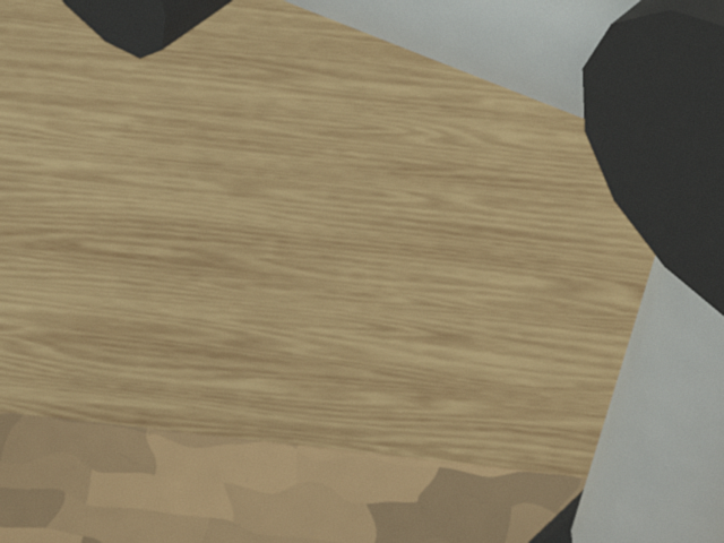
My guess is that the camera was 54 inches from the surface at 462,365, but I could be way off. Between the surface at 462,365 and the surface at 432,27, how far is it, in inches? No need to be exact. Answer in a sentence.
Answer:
Between the surface at 432,27 and the surface at 462,365, the distance is 48 inches.
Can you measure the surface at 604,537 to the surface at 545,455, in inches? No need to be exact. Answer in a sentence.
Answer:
Measured in 3D, the distance from the surface at 604,537 to the surface at 545,455 is 40 inches.
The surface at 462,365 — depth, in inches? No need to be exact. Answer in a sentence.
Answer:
The range from the camera to the surface at 462,365 is 63 inches.
